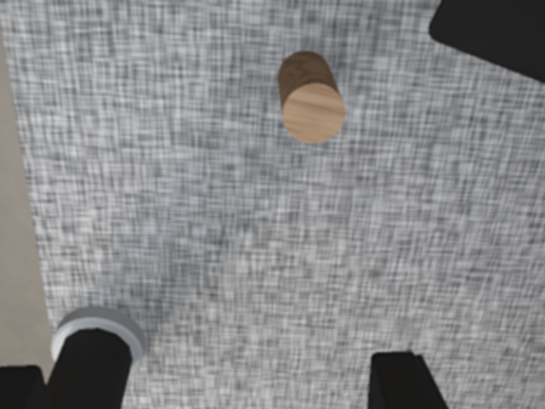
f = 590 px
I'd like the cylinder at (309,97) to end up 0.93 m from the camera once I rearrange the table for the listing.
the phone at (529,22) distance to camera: 0.44 m
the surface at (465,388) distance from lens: 0.635 m
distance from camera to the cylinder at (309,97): 0.386 m
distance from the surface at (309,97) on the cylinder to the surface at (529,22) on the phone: 0.186 m
